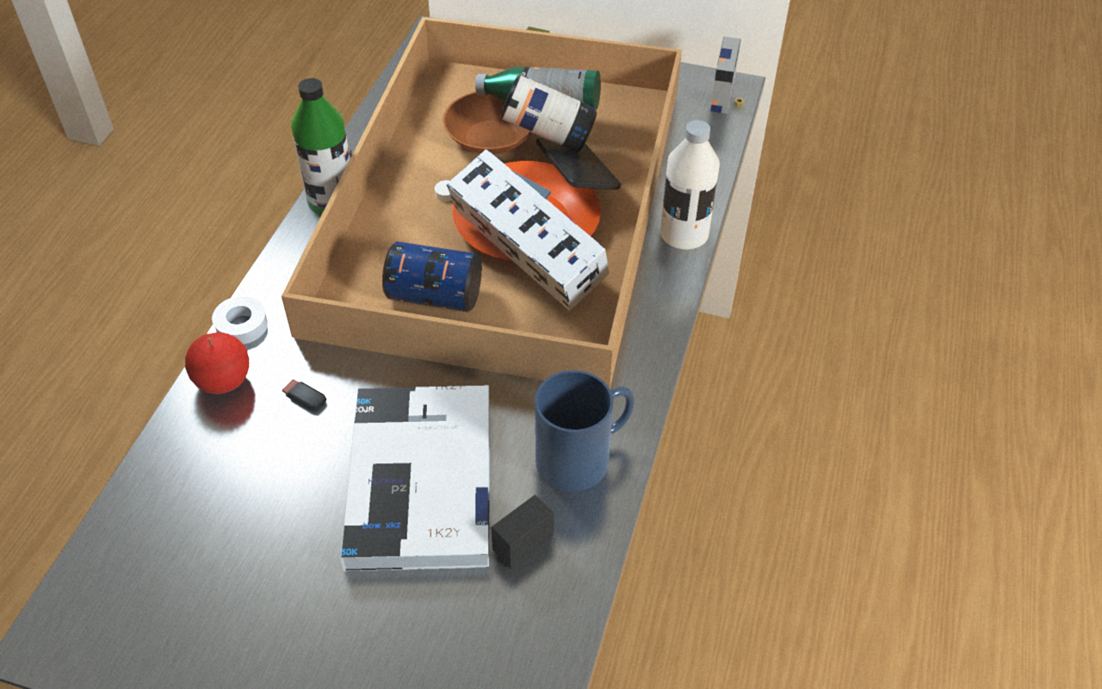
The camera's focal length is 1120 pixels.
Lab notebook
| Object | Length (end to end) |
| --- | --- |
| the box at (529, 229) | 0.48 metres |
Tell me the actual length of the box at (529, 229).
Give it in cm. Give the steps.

True size ≈ 48.0 cm (given)
Answer: 48.0 cm
